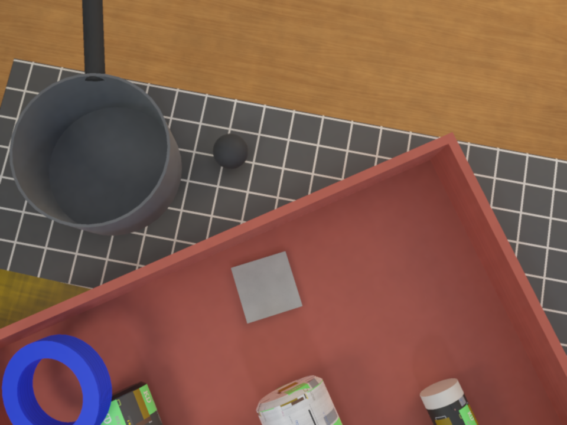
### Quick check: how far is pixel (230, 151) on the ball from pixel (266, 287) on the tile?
Approx. 16.6 cm

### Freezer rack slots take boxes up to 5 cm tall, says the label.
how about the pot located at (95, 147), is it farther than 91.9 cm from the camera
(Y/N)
N

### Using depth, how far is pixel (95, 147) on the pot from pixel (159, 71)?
Approx. 87.2 cm

